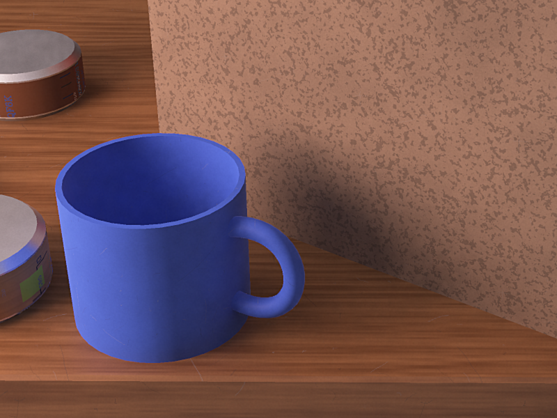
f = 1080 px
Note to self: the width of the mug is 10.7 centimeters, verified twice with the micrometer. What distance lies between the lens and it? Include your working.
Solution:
True size = 10.7 cm (given)
Opposite edges: (66, 261), (278, 229)
Apparent size = sqrt((278 - 66)^2 + (261 - 229)^2) = 214 px
Distance from the camera = focal length * true size / apparent size = 1080 * 10.7 / 214 = 54.0 cm
